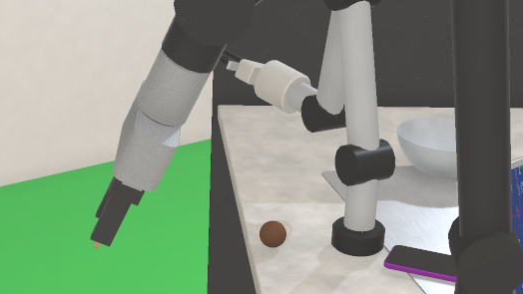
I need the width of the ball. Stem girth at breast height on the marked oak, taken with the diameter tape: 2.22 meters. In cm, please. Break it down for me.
Distance ≈ 155.4 cm
Edge pixels: (263, 224), (282, 243)
Span in pixels = √((282 − 263)² + (243 − 224)²) = 27 px
Focal length ≈ 1070 px
Actual span = distance × span in pixels ÷ focal length = 155.4 × 27 ÷ 1070 = 3.9 cm
